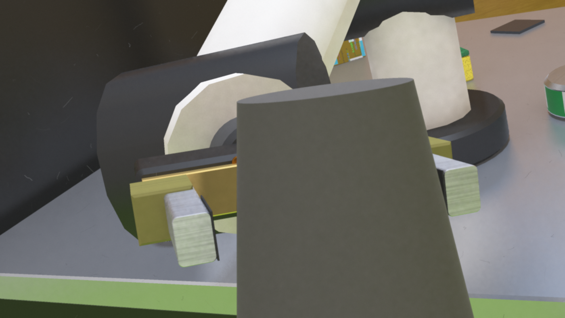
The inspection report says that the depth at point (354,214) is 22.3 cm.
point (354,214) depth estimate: 22.3 cm.
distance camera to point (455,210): 27.7 cm.
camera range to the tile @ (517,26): 119.3 cm.
